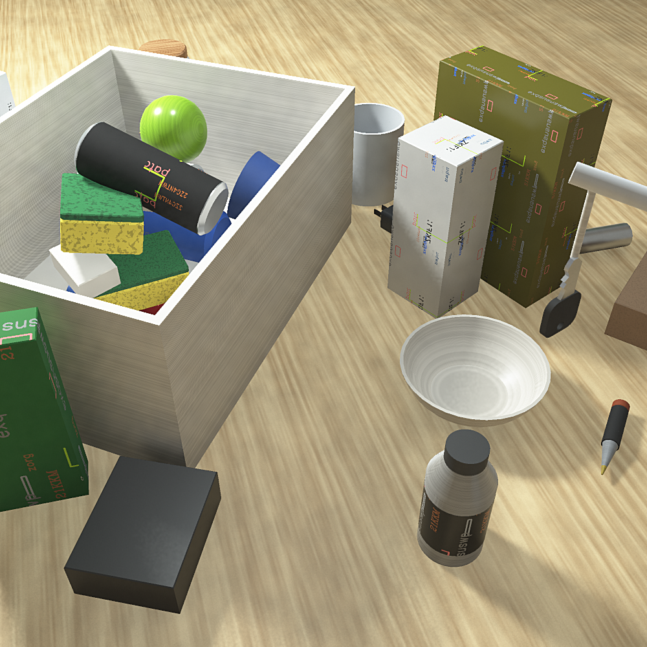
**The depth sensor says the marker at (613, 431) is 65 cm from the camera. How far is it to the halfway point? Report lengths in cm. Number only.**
32.5

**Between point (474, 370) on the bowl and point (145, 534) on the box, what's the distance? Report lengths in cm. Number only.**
33.7

